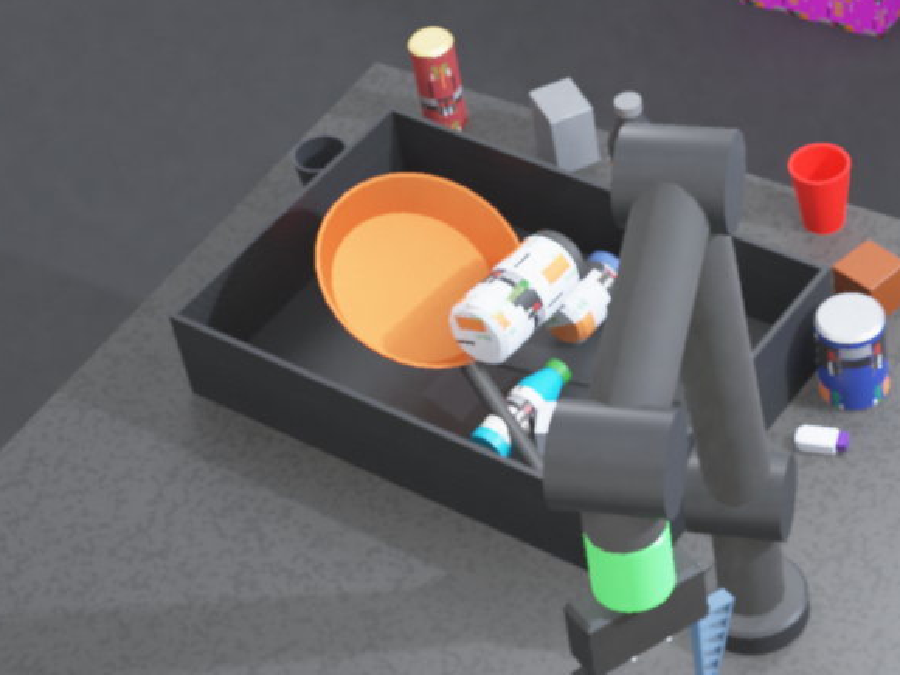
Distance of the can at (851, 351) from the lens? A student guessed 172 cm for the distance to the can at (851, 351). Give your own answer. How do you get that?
True span ≈ 12.6 cm
Edges: (848, 293), (854, 410)
Apparent span = √((854 − 848)² + (410 − 293)²) = 117 px
Focal length ≈ 2630 px
Depth = focal length × true span / apparent span = 2630 × 12.6 / 117 = 283.2 cm
